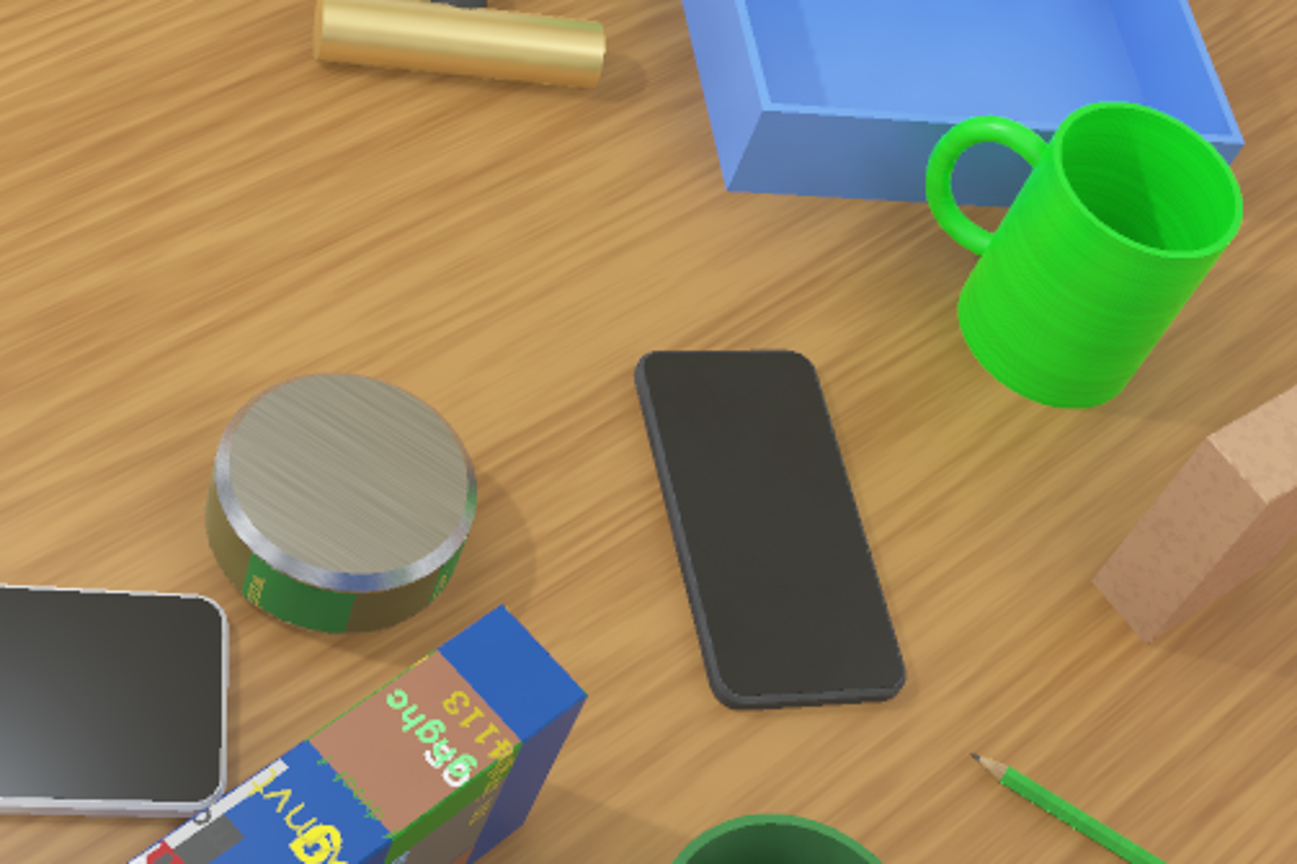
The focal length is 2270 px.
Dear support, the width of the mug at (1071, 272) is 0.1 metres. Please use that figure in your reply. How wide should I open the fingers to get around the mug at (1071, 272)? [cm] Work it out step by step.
True span ≈ 10.0 cm (given)
There's nothing to calculate: the width is 10.0 cm.
